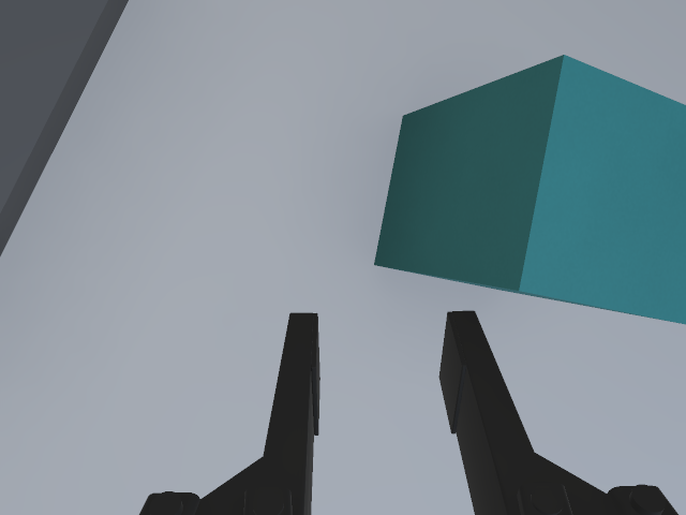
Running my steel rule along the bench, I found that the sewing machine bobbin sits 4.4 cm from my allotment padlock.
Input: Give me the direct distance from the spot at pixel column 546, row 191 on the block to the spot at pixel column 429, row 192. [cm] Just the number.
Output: 4.3
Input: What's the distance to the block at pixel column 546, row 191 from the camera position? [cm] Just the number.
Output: 11.1
